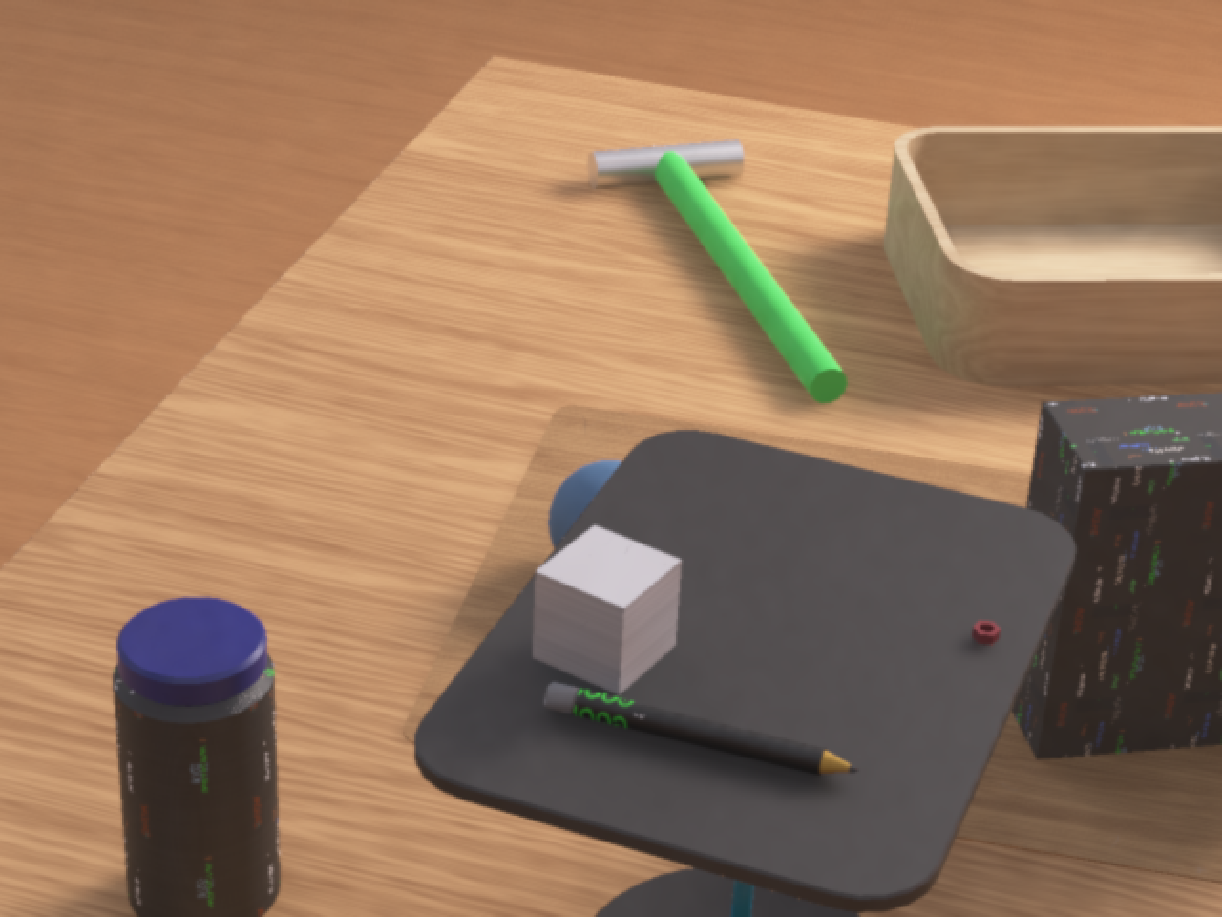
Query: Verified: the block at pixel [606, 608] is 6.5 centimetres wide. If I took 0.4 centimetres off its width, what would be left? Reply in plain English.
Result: It works out to 6.1 centimetres.
